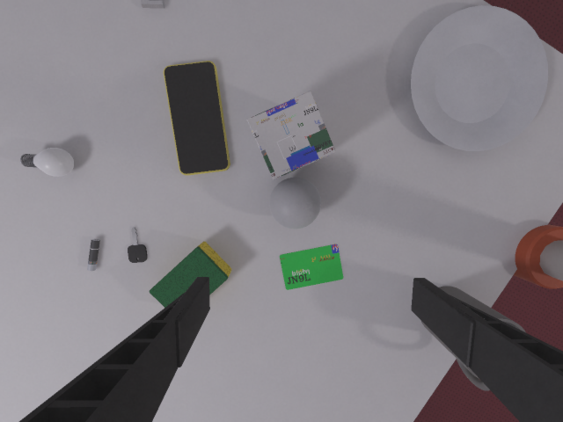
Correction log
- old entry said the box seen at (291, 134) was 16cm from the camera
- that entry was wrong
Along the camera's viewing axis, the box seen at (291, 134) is 28.1cm out.
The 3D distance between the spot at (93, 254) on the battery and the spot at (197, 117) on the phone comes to 23.8cm.
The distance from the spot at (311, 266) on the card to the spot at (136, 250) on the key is 25cm.
